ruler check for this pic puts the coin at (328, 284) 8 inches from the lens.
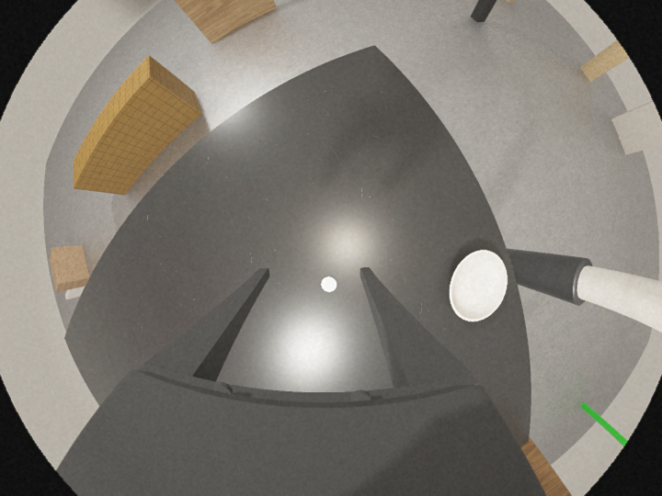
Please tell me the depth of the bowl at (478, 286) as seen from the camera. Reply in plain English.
The distance from the camera to the bowl at (478, 286) is 7 inches.

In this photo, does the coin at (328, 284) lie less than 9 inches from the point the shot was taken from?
Yep.

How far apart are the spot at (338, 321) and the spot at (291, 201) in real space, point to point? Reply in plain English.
As the crow flies, the spot at (338, 321) to the spot at (291, 201) is 5 inches.

